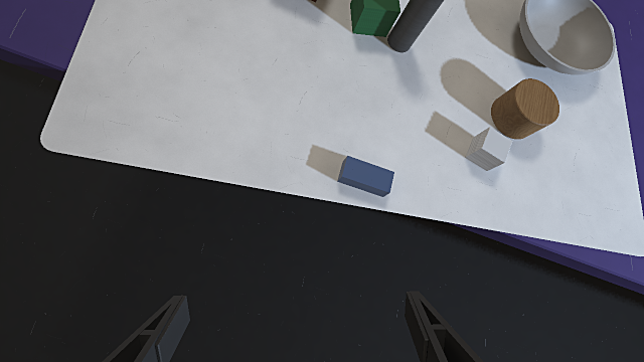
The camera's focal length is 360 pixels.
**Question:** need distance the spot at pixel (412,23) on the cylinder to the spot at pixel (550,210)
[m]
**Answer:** 0.241 meters

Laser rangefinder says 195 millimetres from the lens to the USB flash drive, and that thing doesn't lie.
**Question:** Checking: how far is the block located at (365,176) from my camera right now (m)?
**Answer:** 0.324 meters

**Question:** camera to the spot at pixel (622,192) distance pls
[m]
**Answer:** 0.407 meters

